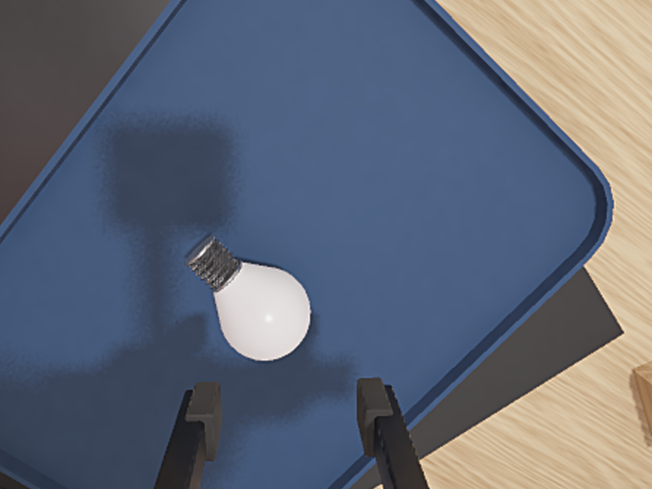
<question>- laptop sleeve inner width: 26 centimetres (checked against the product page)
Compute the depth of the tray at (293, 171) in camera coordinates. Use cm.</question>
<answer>19.9 centimetres</answer>
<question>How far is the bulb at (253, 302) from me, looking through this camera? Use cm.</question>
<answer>18.1 centimetres</answer>
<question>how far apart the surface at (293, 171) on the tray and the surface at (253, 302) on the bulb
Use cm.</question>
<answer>5.9 centimetres</answer>
